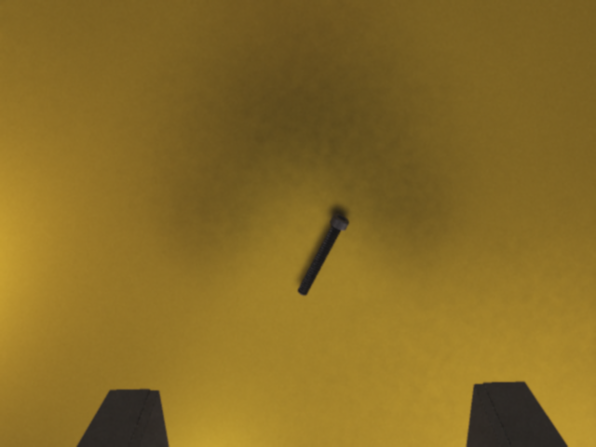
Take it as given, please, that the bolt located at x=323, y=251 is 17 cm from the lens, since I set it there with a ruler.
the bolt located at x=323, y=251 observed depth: 17 cm
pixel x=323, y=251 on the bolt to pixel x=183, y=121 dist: 6 cm
